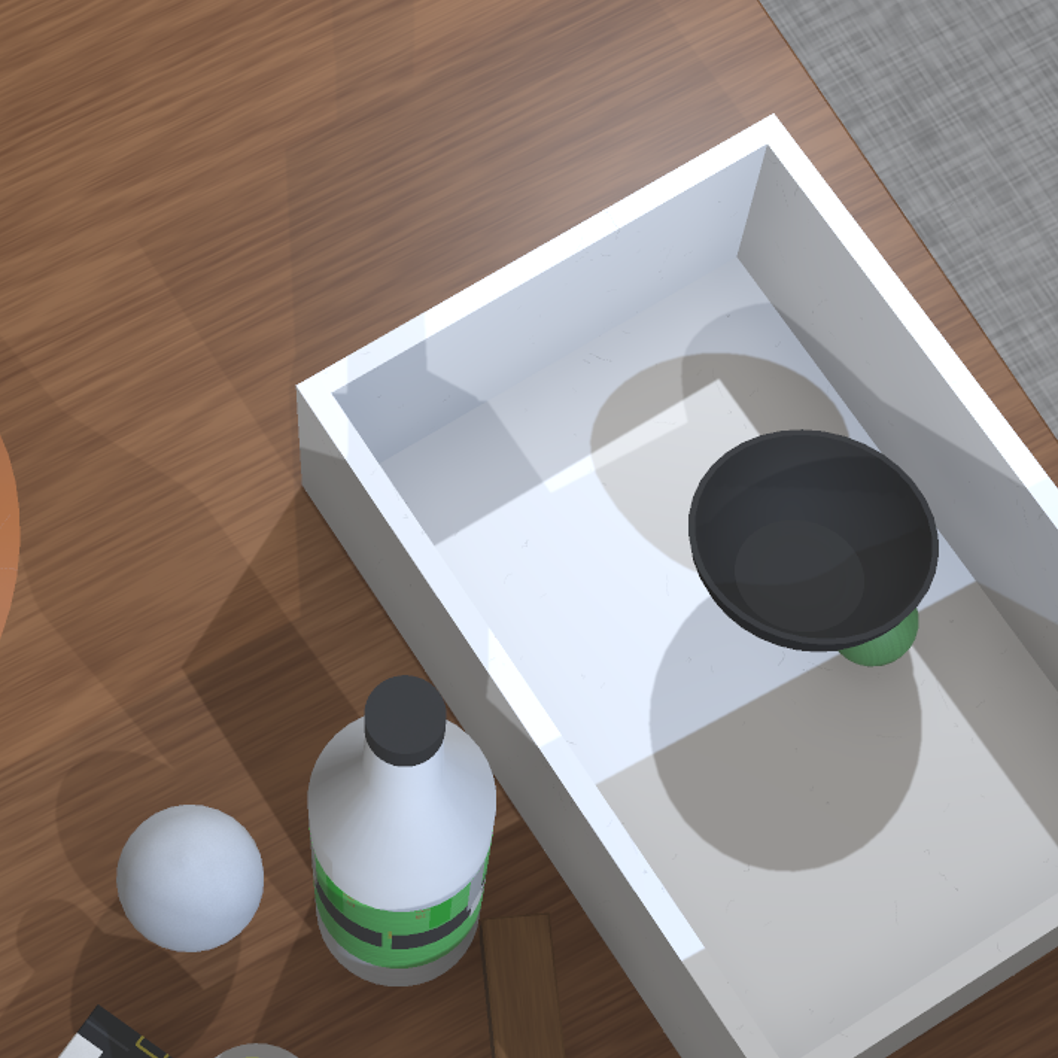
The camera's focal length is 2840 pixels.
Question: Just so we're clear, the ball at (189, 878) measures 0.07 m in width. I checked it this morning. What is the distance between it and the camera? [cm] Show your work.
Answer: Actual size: about 7.0 cm (as stated)
Endpoints: (116, 878), (263, 878)
Size in pixels = 263 - 116 = 147 px
Depth = focal length * actual size / size in pixels = 2840 * 7.0 / 147 = 135.2 cm
